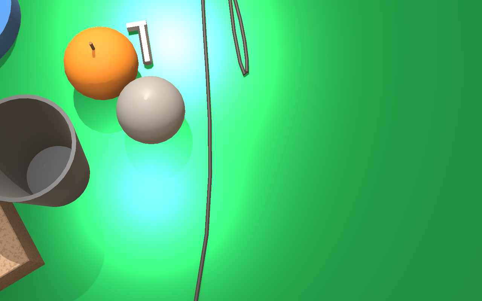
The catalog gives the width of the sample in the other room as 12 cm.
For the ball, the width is 5.4 cm.
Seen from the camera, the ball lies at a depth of 44 cm.
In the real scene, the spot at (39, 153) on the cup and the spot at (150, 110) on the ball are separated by 11.6 cm, point to point.
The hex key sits 50.8 cm from the camera.
